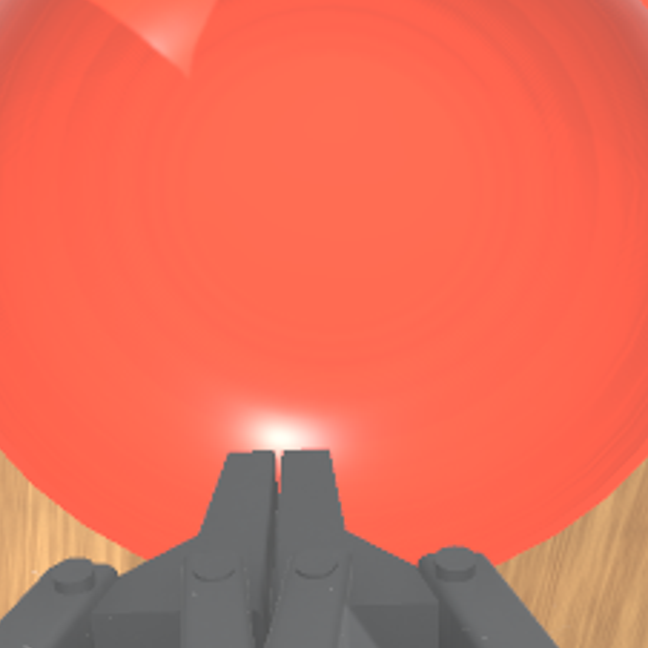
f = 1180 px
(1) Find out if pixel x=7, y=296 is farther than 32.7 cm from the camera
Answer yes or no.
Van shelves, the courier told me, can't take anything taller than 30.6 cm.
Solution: No.
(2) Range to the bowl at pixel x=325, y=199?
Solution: About 29.6 cm from the camera.
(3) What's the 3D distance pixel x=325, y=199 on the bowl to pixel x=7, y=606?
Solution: About 16.3 cm apart.
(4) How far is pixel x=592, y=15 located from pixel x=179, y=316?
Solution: Approximately 12.9 cm.
